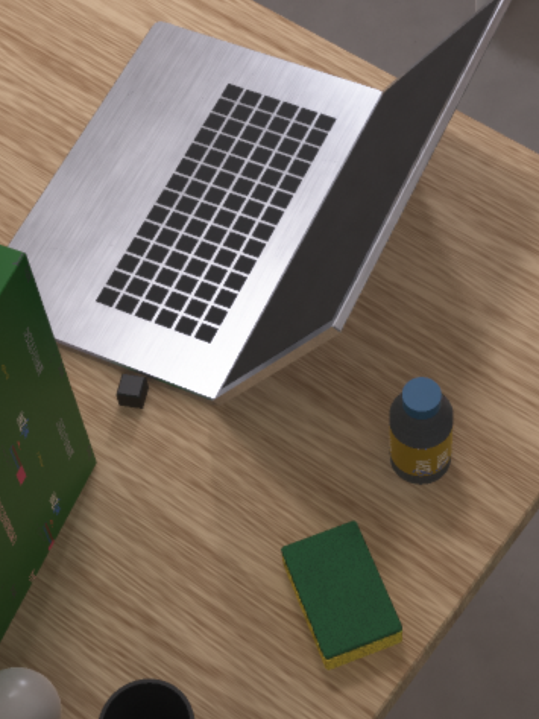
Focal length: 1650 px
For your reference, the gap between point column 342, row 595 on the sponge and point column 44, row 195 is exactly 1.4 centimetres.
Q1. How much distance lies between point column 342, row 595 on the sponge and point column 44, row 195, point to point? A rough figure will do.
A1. 1.4 centimetres can't be right. It looks like about 48 centimetres.

